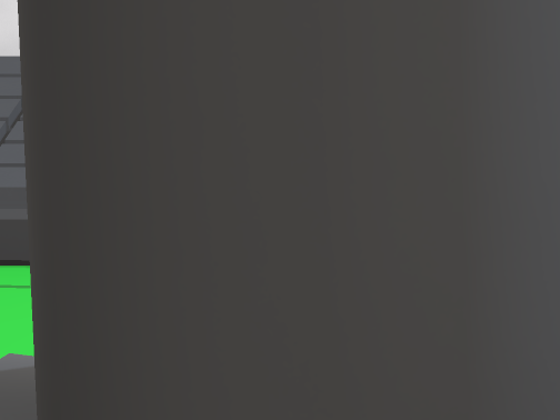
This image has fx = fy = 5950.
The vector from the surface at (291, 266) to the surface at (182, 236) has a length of 1.2 cm.
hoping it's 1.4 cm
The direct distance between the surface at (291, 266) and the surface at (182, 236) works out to 1.2 cm.
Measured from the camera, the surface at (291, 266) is 61.4 cm away.
